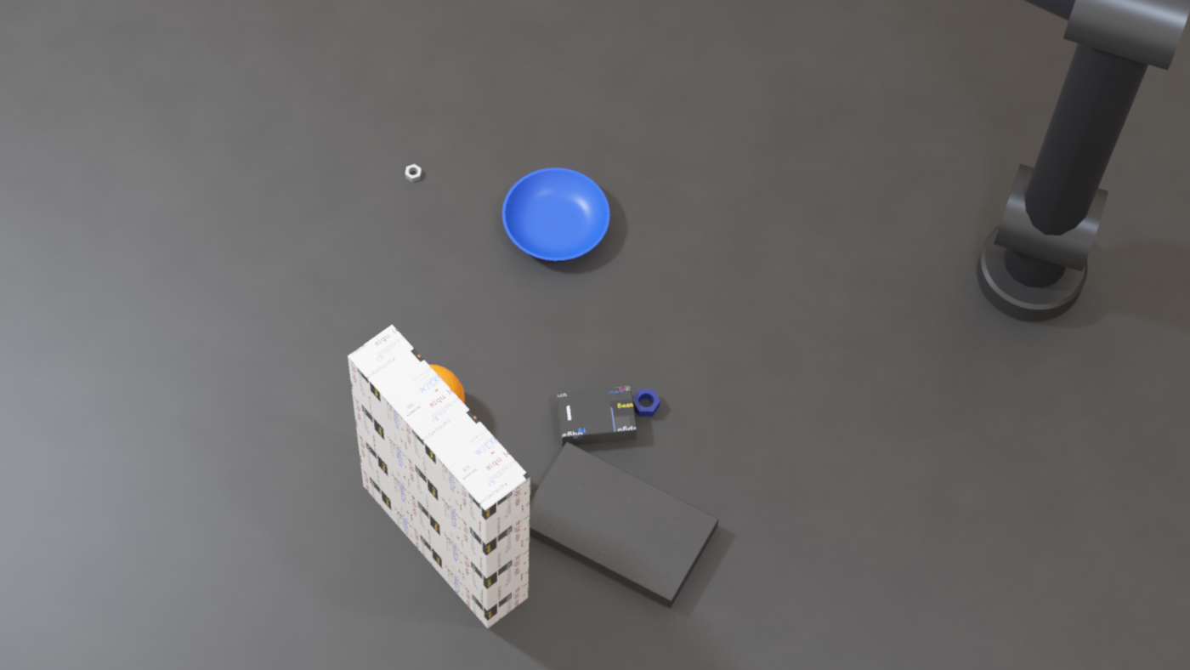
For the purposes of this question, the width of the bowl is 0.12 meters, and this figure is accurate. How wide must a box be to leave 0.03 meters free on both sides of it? 0.18 meters.
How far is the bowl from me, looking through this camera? 2.9 meters.
